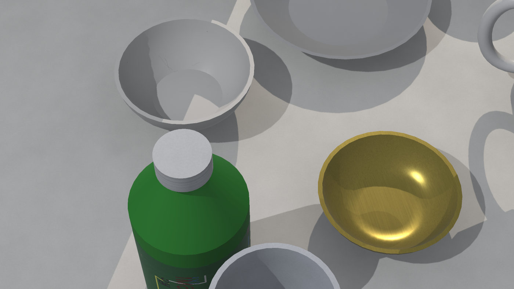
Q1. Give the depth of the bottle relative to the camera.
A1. about 439 mm

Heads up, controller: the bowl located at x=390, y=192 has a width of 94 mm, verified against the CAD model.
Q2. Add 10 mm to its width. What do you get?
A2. 104 mm

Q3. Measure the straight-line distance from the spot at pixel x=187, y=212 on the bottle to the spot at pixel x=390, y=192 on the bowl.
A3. about 195 mm

